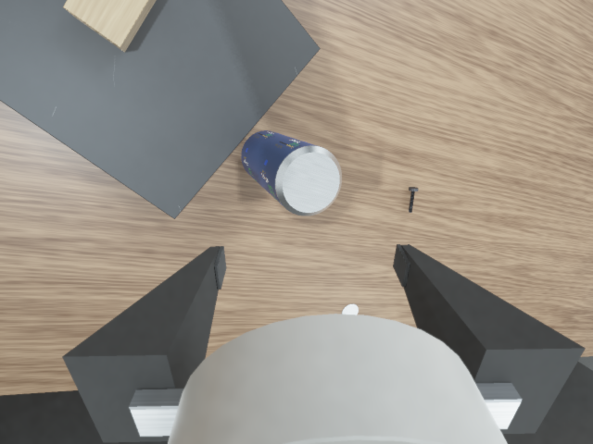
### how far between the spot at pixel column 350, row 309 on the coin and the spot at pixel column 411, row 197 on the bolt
about 17.4 centimetres

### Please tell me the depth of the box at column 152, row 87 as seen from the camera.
about 29.2 centimetres

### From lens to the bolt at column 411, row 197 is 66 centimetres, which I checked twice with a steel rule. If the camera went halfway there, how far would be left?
33 centimetres

